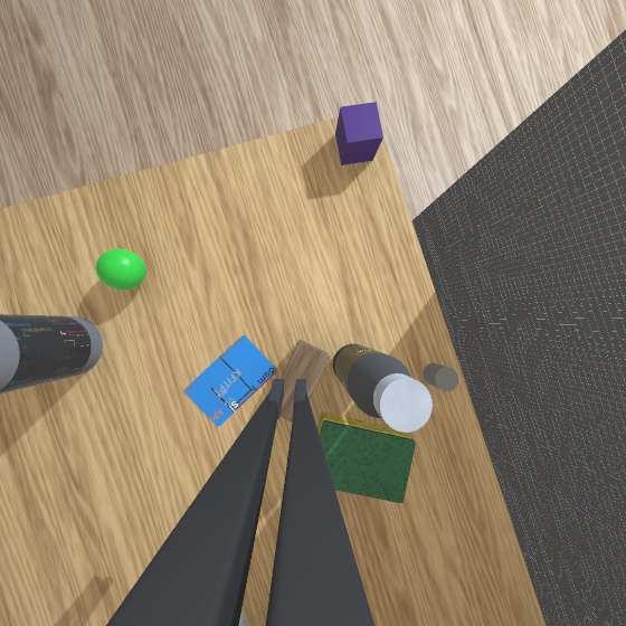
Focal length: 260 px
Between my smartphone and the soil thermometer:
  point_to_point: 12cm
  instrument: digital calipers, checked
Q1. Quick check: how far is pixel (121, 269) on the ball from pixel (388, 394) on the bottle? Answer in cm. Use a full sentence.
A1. Between pixel (121, 269) on the ball and pixel (388, 394) on the bottle, the distance is 25.2cm.

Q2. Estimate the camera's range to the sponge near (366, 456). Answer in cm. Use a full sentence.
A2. Measured from the camera, the sponge near (366, 456) is 25cm away.

